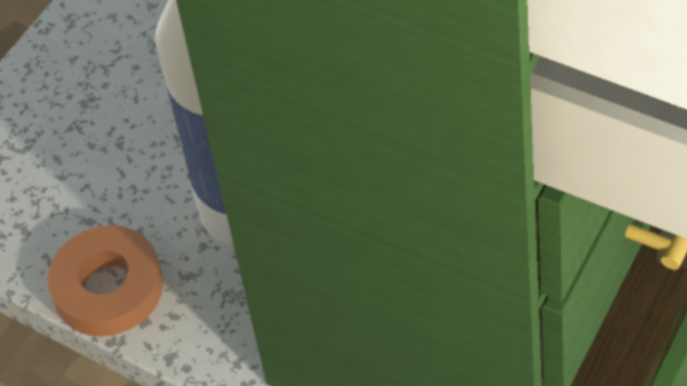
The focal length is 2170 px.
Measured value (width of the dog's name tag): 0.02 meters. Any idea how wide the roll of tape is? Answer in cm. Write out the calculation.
Depth ≈ 138.4 cm
Edge pixels: (51, 298), (157, 263)
Span in pixels = √((157 - 51)² + (298 - 263)²) = 112 px
Physical span = depth × span in pixels / focal length = 138.4 × 112 / 2170 = 7.1 cm
